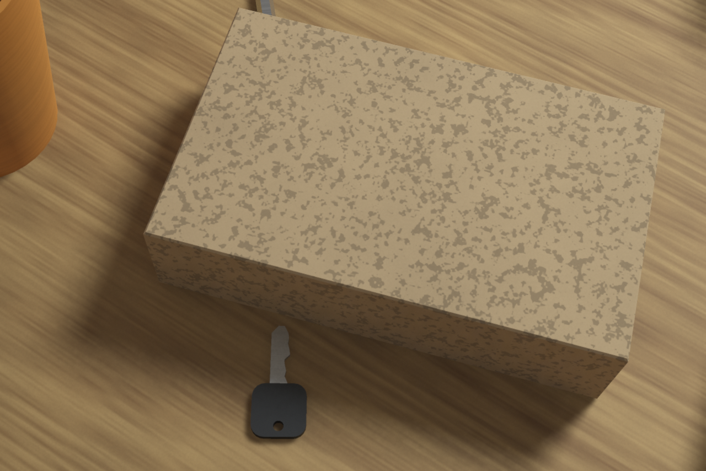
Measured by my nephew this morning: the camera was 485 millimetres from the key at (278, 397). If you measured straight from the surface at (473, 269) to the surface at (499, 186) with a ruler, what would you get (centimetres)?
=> 4.8 centimetres
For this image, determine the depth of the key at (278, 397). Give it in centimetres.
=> 48.5 centimetres
